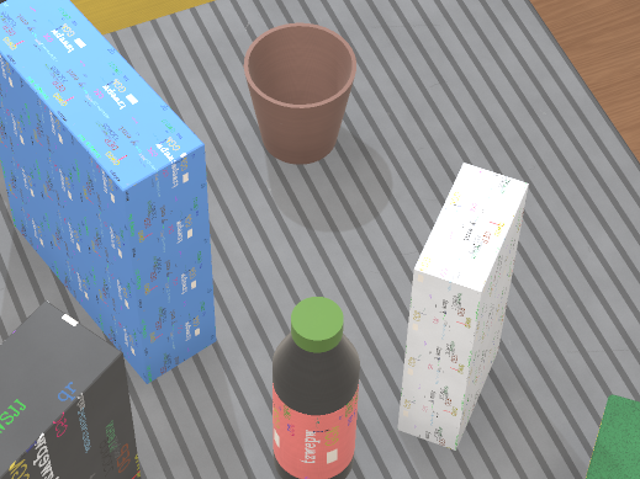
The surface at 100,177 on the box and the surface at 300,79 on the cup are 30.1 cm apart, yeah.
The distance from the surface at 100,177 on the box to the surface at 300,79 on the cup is 30.1 cm.
